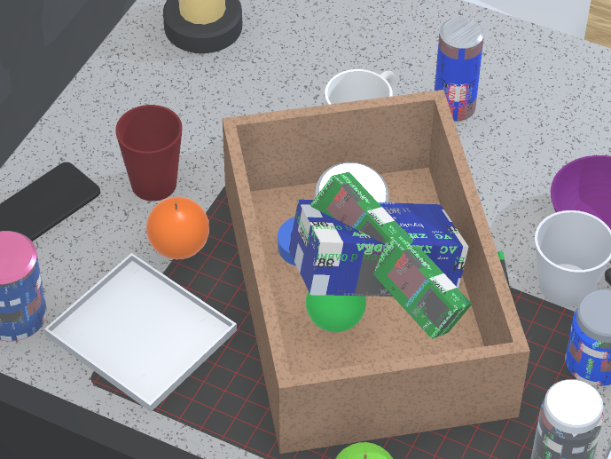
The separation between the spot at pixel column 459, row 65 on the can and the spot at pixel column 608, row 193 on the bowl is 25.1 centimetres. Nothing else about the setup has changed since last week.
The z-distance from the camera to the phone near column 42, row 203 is 219.5 centimetres.
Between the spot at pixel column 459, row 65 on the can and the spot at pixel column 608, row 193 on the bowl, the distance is 25.1 centimetres.
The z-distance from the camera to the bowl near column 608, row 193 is 221.3 centimetres.
